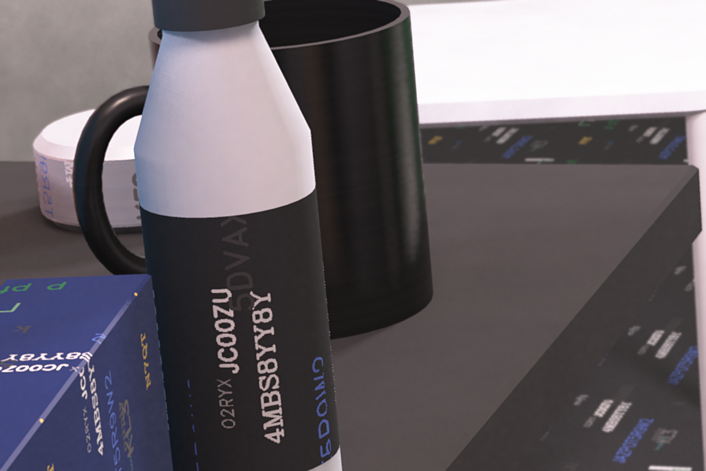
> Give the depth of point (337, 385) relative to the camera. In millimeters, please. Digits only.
848
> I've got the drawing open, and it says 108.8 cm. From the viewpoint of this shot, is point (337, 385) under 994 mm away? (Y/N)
N
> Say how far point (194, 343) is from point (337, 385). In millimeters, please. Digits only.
170
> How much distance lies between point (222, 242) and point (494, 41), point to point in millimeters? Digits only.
2378
